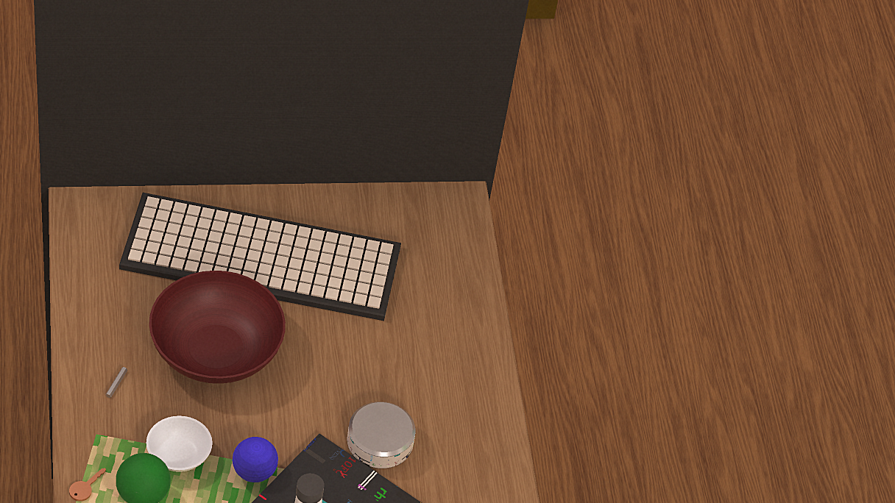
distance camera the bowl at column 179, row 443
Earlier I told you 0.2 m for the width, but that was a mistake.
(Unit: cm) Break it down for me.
Physical size ≈ 7.6 cm
Edge pixels: (156, 423), (203, 461)
Apparent size = √((203 − 156)² + (461 − 423)²) = 60 px
Focal length ≈ 2300 px
Depth = focal length × physical size / apparent size = 2300 × 7.6 / 60 = 291.3 cm
